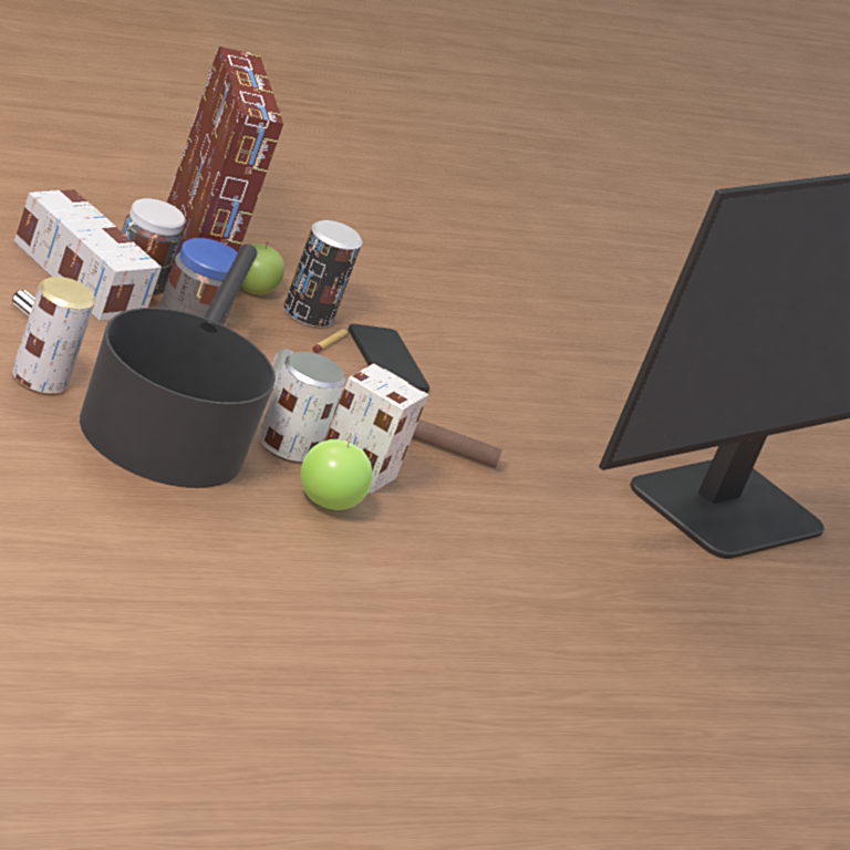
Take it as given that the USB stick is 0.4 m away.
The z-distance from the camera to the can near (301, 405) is 3.69 m.
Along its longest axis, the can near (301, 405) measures 0.13 m.
